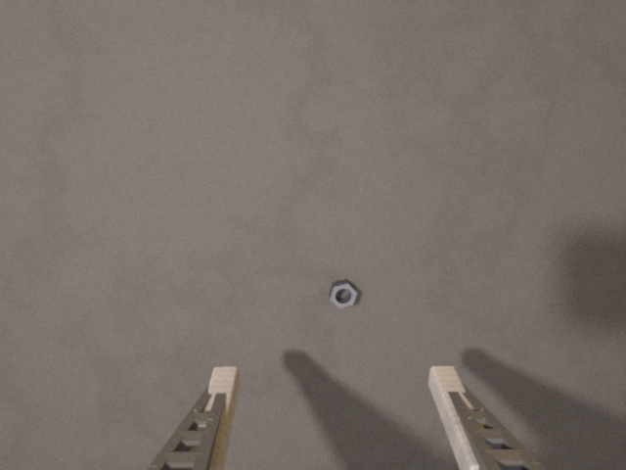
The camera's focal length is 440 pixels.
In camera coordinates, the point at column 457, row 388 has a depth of 13cm.
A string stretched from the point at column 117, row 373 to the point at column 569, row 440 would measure 21cm.
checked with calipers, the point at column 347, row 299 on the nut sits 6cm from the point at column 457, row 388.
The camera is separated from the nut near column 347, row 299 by 19cm.
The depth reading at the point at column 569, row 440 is 23cm.
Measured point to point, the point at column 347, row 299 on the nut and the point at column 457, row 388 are 6cm apart.
